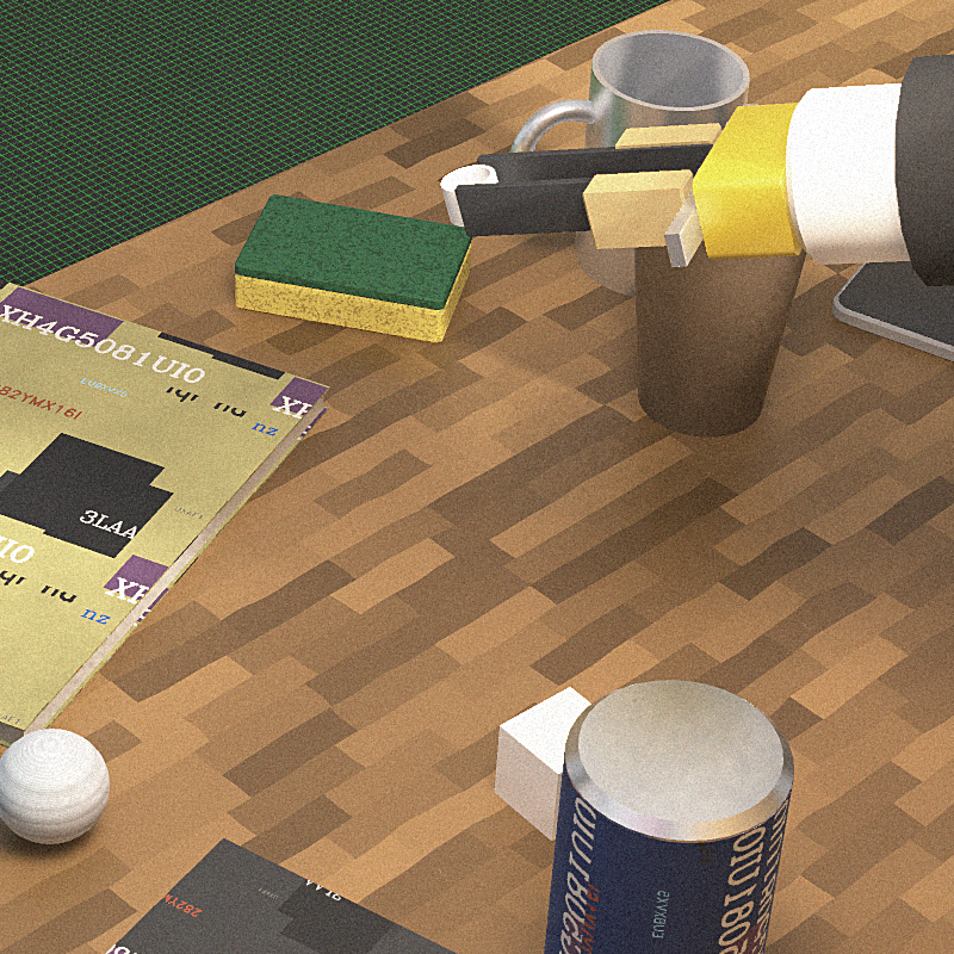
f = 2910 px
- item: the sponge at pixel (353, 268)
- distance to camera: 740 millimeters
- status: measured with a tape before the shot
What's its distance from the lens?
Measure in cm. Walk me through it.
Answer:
Depth = 74.0 cm (as stated)
Answer: 74.0 cm
